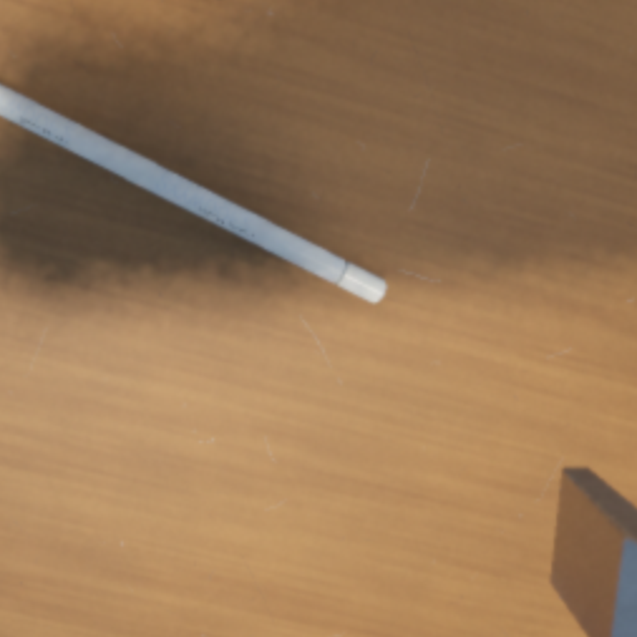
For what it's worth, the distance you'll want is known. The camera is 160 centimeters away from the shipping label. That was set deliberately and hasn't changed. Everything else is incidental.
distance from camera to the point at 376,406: 23.4 centimeters
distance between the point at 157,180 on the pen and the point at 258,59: 4.2 centimeters
